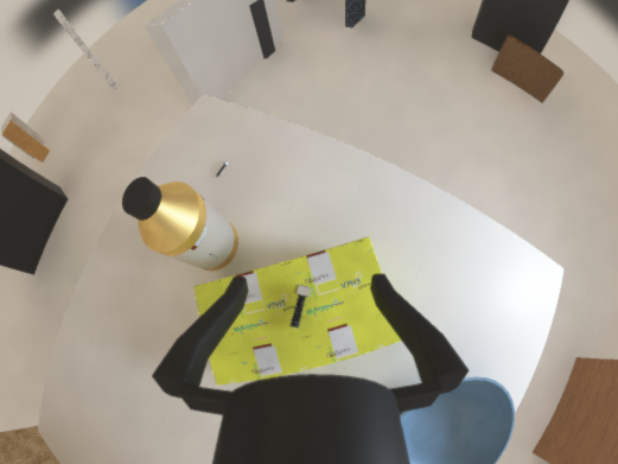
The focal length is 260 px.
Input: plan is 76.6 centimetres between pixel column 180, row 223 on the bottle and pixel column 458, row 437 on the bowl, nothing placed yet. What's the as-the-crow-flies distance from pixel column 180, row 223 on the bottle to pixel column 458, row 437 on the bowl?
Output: 36.6 centimetres
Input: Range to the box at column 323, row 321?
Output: 19.2 centimetres
